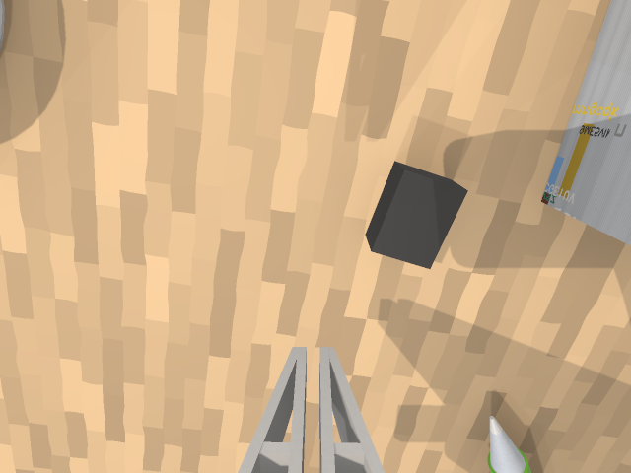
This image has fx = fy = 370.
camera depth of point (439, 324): 150mm
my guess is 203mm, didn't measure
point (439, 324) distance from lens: 150mm
